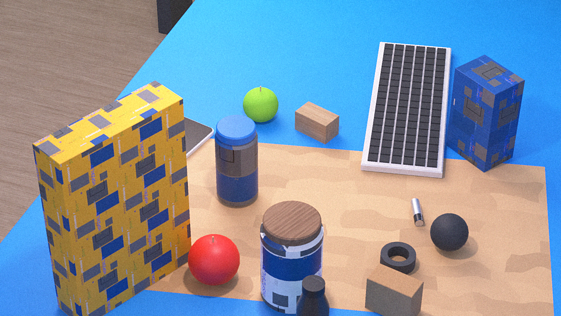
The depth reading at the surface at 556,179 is 1.92 m.
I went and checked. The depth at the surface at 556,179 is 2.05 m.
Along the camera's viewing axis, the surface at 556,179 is 2.05 m out.
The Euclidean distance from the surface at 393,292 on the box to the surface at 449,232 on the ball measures 0.17 m.
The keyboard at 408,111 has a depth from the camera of 2.17 m.
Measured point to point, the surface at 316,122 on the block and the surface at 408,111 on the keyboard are 0.18 m apart.
